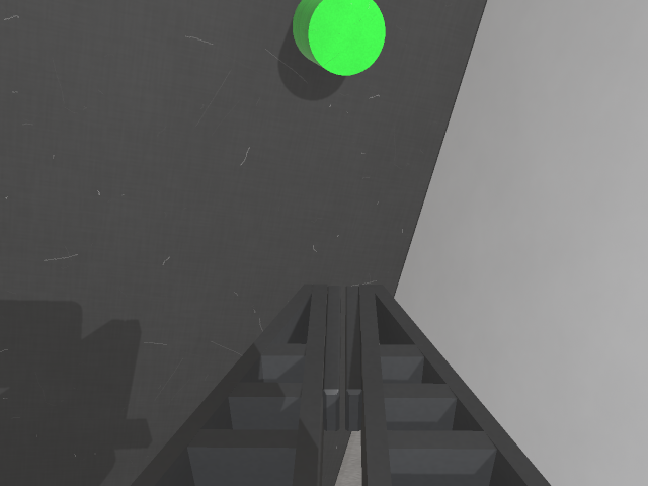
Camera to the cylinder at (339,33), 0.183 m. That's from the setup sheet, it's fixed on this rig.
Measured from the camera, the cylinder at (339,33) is 0.183 m away.
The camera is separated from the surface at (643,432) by 0.3 m.
